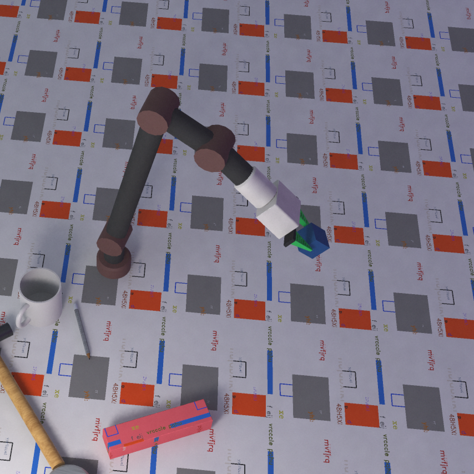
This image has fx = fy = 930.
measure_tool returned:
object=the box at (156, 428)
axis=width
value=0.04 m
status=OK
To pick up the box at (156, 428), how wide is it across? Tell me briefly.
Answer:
The span of the box at (156, 428) from edge to edge is 0.04 m.
